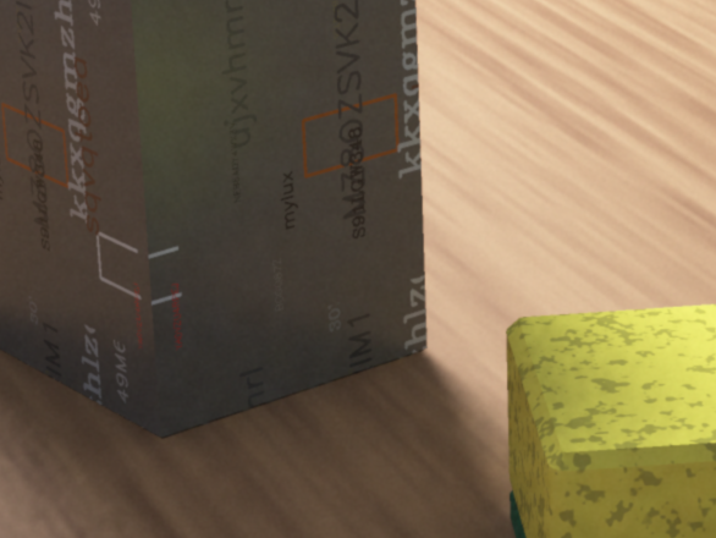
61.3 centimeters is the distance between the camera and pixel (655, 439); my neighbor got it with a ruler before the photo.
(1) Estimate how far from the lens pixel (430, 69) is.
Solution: Depth: 100.2 centimeters.
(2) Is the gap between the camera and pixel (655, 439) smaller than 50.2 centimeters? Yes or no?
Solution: no
